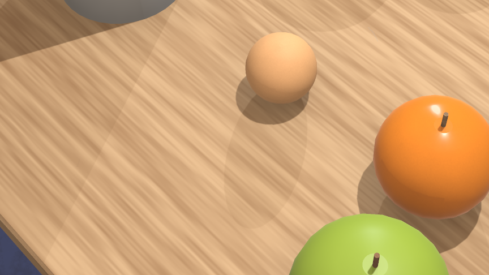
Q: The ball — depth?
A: Approx. 49.5 cm
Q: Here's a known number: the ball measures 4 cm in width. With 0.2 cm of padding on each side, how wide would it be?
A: 4.4 cm
